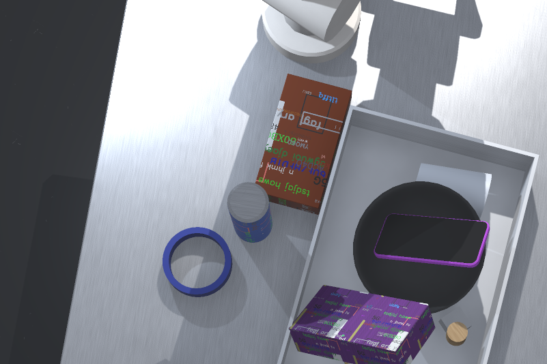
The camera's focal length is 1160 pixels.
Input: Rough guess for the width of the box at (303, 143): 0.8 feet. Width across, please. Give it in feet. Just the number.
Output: 0.3
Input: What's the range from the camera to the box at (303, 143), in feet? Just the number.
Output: 5.2
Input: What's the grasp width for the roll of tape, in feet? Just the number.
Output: 0.3
